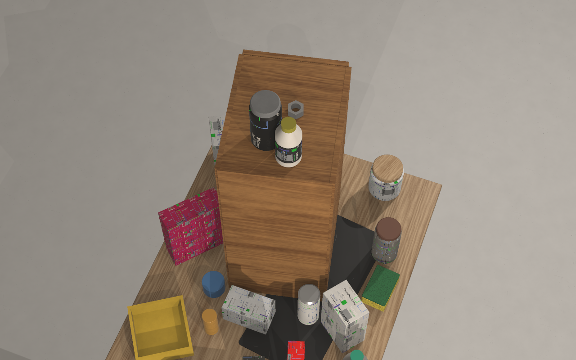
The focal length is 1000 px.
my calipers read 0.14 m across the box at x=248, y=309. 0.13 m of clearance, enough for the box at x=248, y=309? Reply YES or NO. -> NO
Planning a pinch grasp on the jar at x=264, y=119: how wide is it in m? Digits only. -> 0.07
